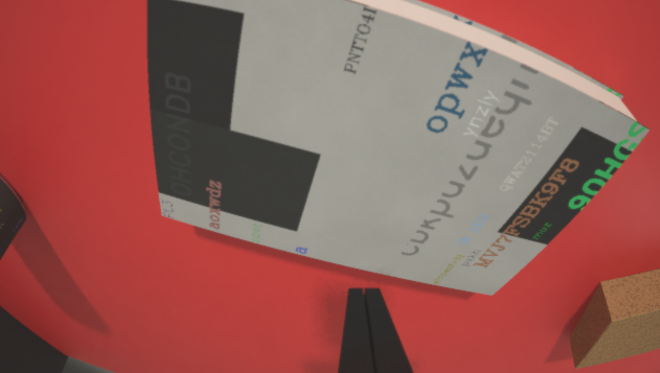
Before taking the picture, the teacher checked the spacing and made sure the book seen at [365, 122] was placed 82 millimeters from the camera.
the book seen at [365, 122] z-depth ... 82 millimeters
